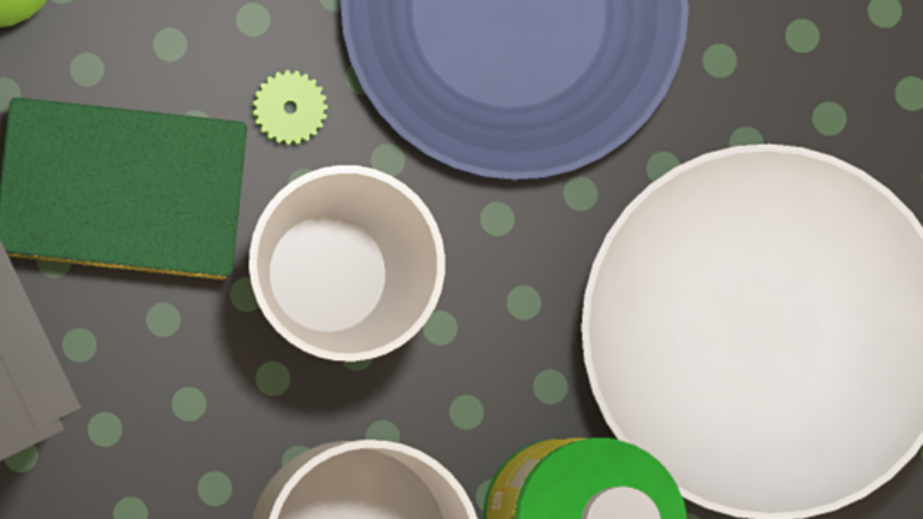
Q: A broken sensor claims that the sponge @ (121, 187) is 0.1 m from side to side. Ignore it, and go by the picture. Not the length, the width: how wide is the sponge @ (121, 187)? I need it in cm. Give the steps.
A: Distance ≈ 156.1 cm
Endpoints: (112, 267), (129, 109)
Span in the image = √((129 − 112)² + (267 − 109)²) = 159 px
Focal length ≈ 3510 px
True span = distance × span in the image / focal length = 156.1 × 159 / 3510 = 7.1 cm
